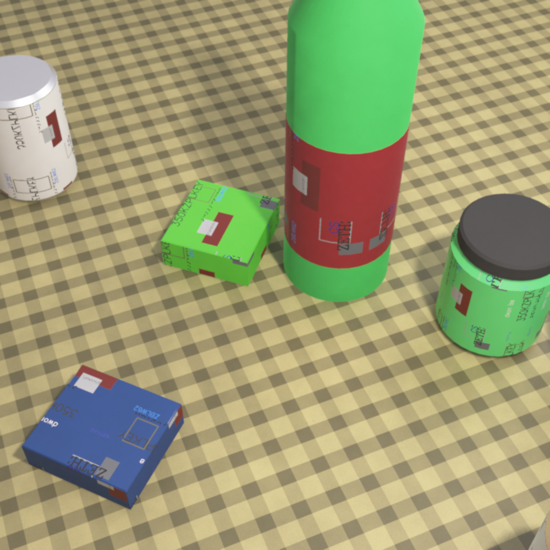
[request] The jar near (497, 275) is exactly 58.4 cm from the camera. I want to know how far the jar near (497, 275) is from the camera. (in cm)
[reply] 58.4 cm
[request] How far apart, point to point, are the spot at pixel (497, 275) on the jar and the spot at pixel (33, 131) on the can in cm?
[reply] 39.5 cm
